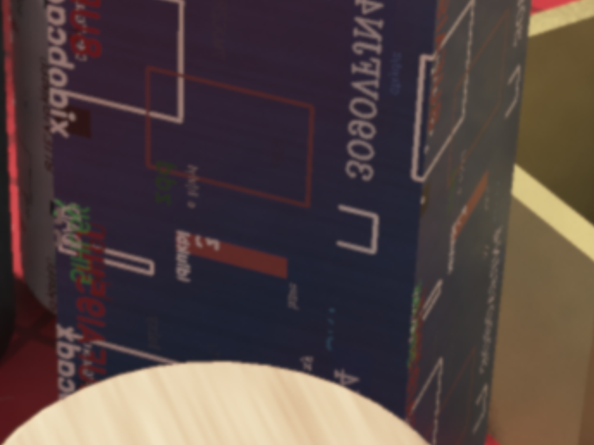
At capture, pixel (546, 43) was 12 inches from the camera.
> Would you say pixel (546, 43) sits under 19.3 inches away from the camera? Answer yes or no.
yes
